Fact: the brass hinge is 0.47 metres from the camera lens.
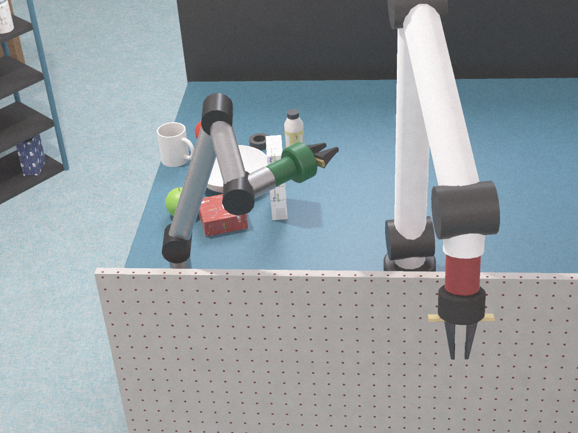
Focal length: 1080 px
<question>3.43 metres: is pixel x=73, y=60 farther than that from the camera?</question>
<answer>yes</answer>
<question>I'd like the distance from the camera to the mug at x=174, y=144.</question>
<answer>about 2.7 metres</answer>
